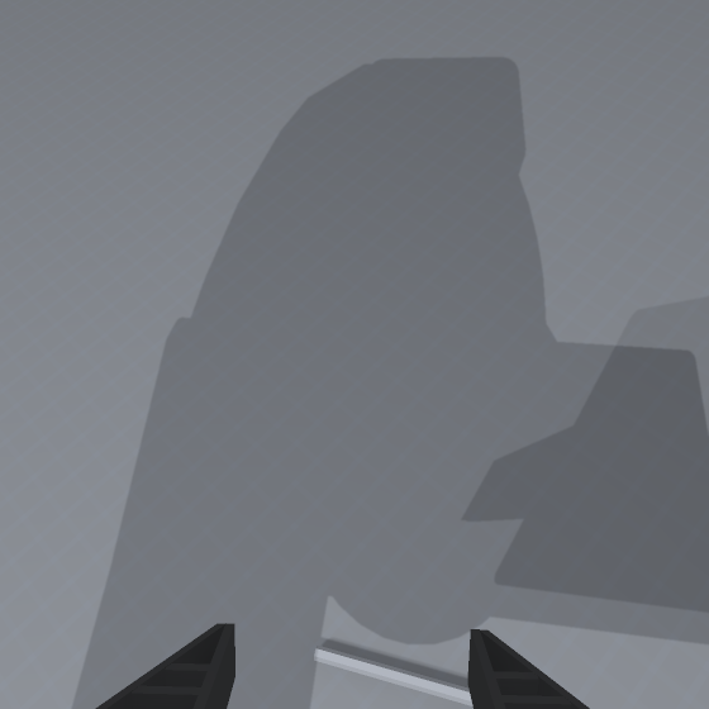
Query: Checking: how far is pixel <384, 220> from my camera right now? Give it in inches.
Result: 8.9in
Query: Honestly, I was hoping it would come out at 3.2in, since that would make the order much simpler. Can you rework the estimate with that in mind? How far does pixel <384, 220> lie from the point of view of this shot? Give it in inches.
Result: 8.9in
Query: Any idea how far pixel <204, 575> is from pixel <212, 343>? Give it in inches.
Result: 2.9in
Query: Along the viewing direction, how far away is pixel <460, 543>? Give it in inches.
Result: 6.5in
